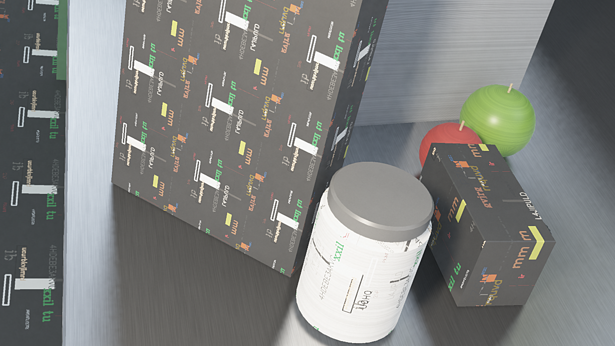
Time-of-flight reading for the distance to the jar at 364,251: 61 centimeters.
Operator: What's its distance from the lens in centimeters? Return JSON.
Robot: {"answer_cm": 61}
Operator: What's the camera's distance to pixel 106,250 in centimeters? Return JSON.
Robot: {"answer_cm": 69.7}
